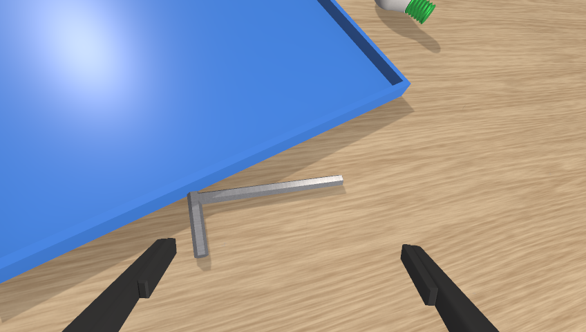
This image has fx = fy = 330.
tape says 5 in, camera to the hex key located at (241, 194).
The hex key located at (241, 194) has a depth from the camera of 5 in.
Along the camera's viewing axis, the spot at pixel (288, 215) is 5 in out.
